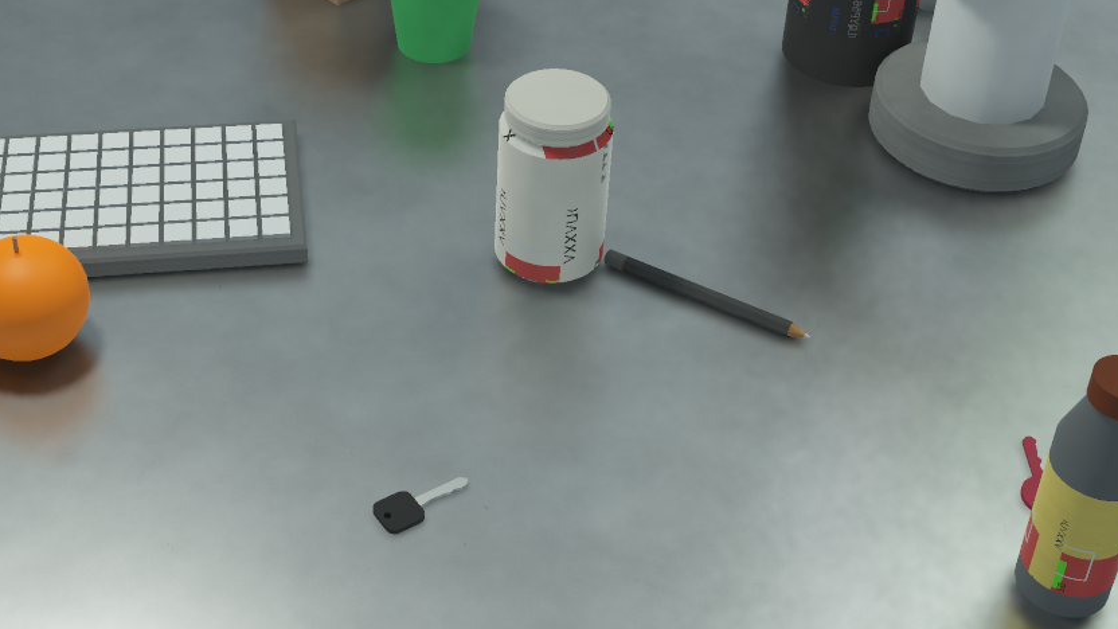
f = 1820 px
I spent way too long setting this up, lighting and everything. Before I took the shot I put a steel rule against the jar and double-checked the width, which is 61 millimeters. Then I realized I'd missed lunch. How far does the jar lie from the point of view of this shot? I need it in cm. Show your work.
Physical span = 6.1 cm (your figure)
Opposite edges: (497, 173), (607, 178)
Span in pixels = sqrt((607 - 497)^2 + (178 - 173)^2) = 110 px
Depth = focal length * physical span / span in pixels = 1820 * 6.1 / 110 = 100.9 cm
